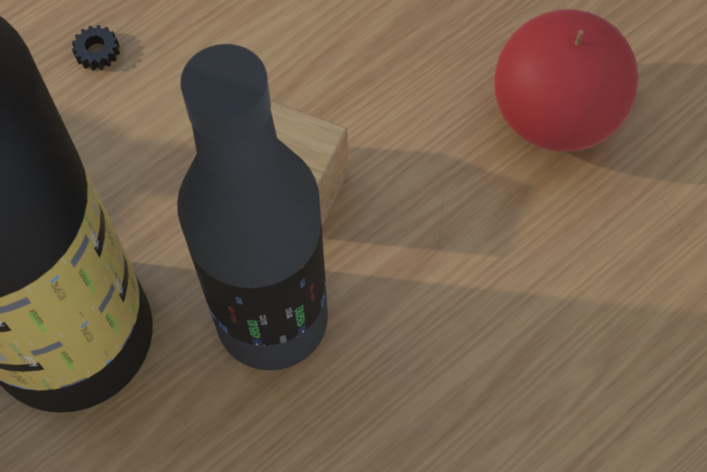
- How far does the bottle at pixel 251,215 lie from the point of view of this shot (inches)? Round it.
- 17 inches
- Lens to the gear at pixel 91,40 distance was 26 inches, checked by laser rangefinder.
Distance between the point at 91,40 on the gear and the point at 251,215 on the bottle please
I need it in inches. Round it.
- 11 inches
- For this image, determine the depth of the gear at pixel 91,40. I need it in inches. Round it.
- 26 inches
